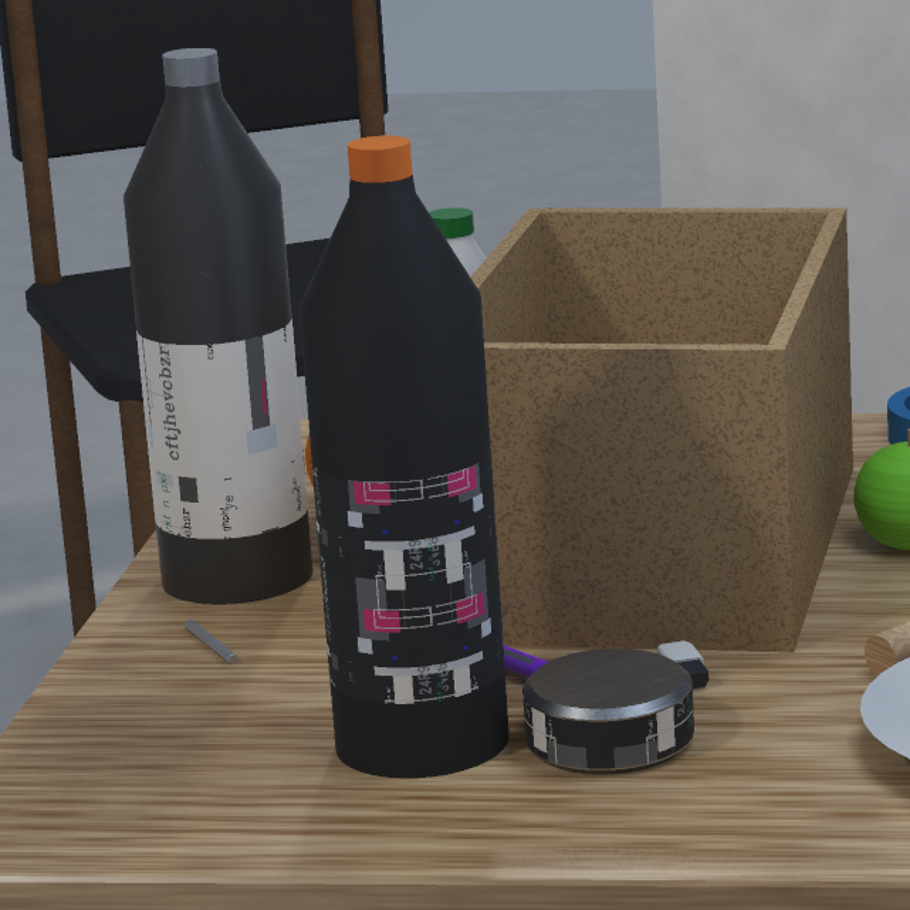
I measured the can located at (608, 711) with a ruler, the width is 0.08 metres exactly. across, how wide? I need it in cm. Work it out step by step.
Real size: about 8.0 cm (given)
No estimate is needed, so the answer is 8.0 cm.
